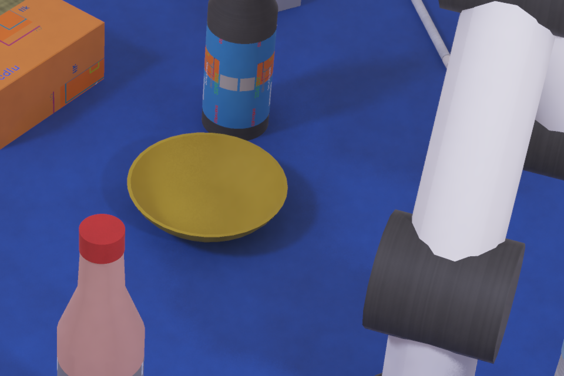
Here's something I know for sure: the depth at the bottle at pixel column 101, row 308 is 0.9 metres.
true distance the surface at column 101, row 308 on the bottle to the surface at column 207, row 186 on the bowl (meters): 0.3
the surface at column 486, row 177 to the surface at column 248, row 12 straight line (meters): 0.3
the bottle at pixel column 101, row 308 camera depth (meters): 0.9
